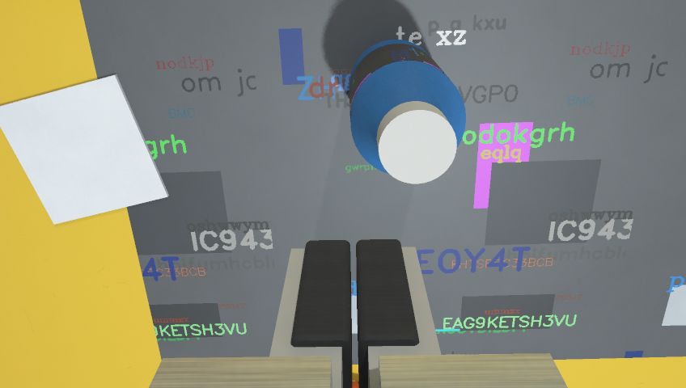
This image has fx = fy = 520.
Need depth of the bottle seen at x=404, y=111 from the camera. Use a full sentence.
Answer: The bottle seen at x=404, y=111 has a depth from the camera of 0.196 m.
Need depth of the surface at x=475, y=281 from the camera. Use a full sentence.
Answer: The distance between the lens and the surface at x=475, y=281 is 0.353 m.
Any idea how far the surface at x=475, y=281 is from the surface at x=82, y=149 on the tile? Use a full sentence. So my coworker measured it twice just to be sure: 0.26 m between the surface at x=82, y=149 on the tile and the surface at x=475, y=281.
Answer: The Euclidean distance from the surface at x=82, y=149 on the tile to the surface at x=475, y=281 measures 0.26 m.
